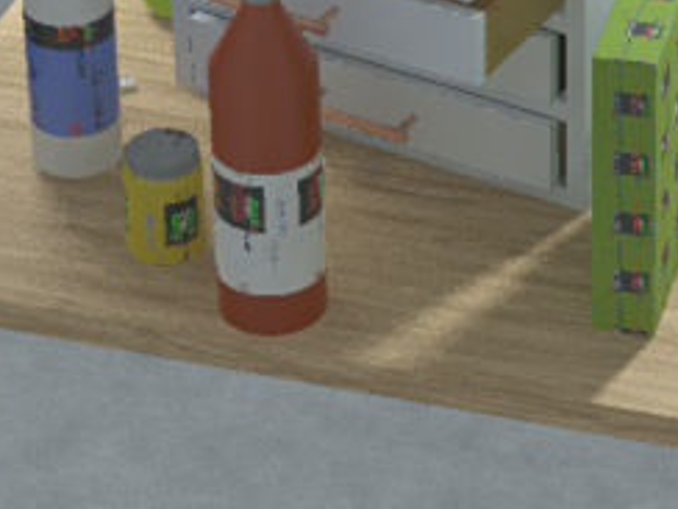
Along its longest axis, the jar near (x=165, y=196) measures 11 centimetres.
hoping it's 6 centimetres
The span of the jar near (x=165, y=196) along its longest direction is 11 centimetres.
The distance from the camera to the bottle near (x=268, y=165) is 397 centimetres.
